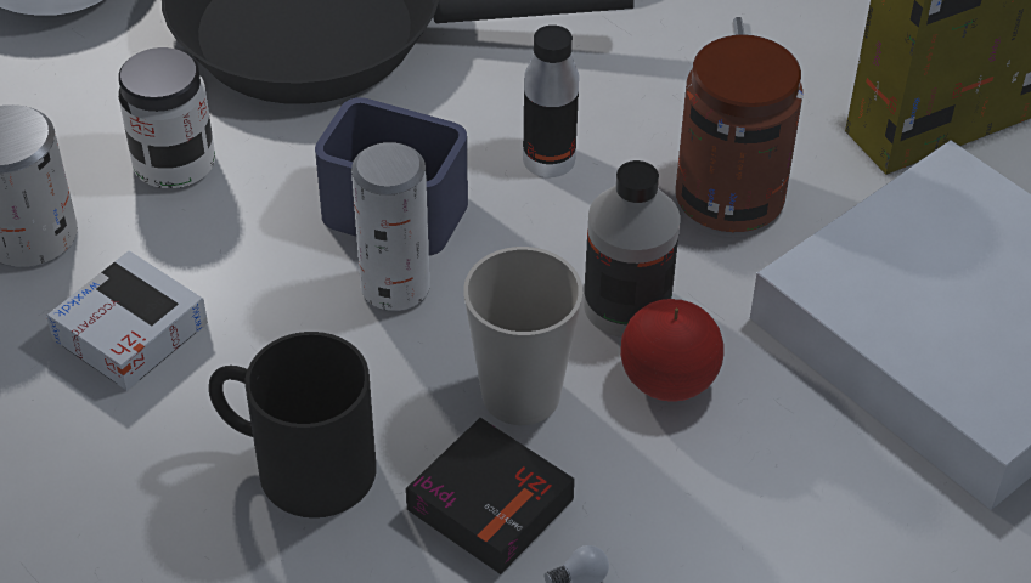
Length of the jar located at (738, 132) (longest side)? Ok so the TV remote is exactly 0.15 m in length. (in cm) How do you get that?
Depth ≈ 143.1 cm
Opposite edges: (728, 230), (750, 35)
Size in the image = √((750 - 728)² + (230 - 35)²) = 196 px
Focal length ≈ 1850 px
Physical size = depth × size in the image / focal length = 143.1 × 196 / 1850 = 15.2 cm
